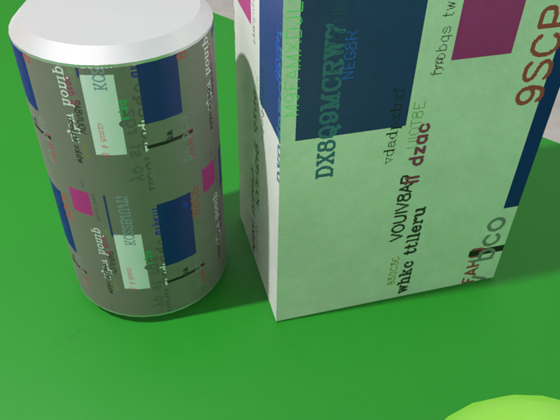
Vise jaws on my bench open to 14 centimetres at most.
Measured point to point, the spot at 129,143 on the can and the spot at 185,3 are 5 centimetres apart.
